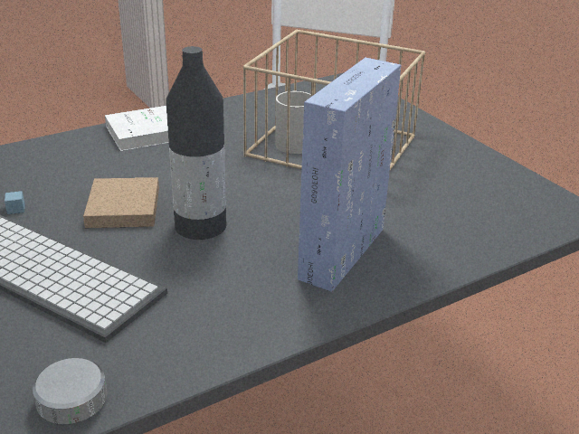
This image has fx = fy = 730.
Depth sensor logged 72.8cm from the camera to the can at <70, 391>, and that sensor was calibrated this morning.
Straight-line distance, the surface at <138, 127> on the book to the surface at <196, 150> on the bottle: 35.1cm.
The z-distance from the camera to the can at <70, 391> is 72.8cm.
